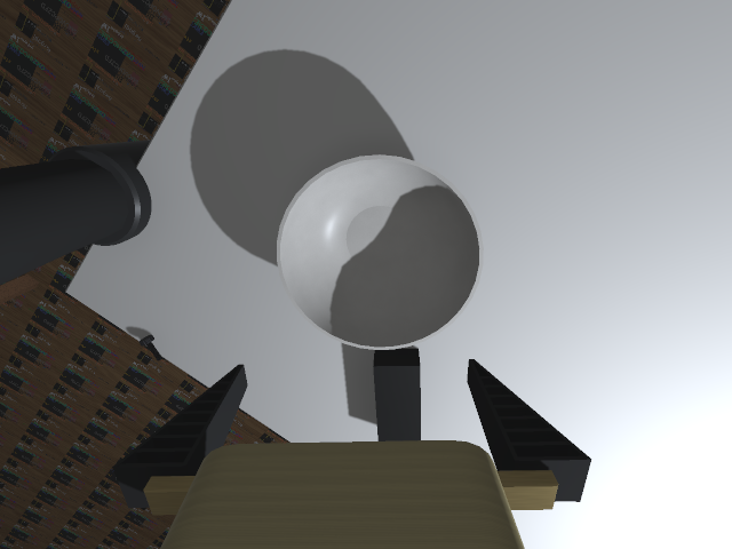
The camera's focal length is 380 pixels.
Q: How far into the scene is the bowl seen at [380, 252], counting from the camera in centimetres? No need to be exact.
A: 36 cm
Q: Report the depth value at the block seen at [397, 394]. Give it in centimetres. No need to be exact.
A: 38 cm
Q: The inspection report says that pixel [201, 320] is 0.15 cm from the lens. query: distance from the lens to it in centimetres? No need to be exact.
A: That 0.15 cm doesn't fit this picture. I'd estimate 40 cm.
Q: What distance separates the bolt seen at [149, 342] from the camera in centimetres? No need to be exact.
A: 40 cm
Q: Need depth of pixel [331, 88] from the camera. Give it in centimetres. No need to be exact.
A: 31 cm
